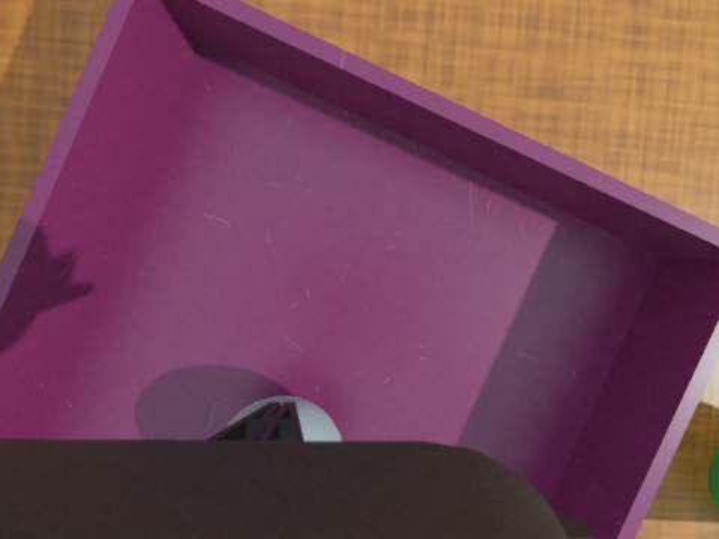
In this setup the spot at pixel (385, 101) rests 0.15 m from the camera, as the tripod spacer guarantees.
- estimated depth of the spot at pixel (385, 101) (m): 0.15
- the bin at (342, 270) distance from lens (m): 0.186
